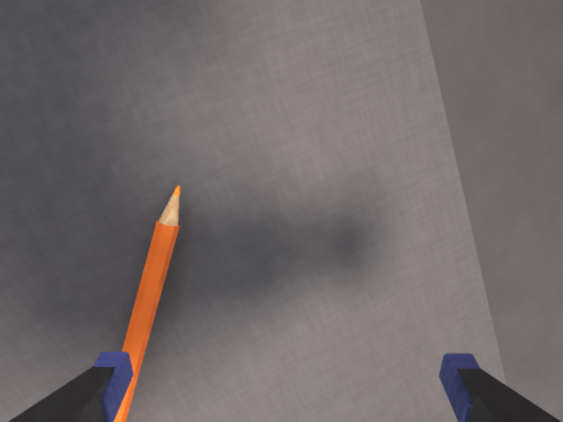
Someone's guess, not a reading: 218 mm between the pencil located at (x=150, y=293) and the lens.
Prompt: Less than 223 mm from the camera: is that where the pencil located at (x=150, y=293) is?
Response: yes

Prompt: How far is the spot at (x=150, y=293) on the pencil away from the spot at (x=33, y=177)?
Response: 53 mm

